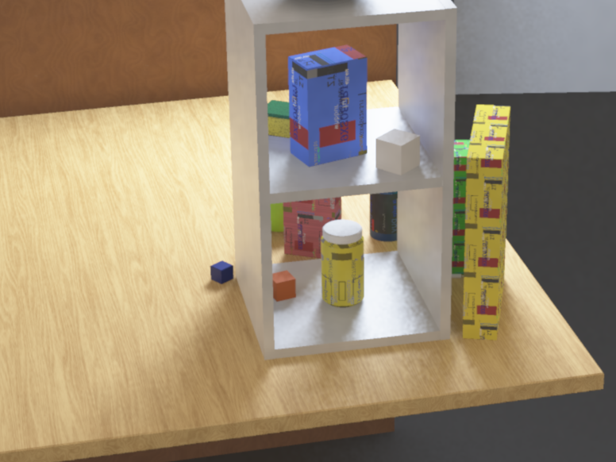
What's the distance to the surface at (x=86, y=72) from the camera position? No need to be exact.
12 ft
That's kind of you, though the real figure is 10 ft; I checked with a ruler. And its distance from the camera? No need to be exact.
10 ft
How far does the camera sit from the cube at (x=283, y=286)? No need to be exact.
8 ft
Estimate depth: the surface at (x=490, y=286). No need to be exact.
8 ft
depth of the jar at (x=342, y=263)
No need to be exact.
8 ft
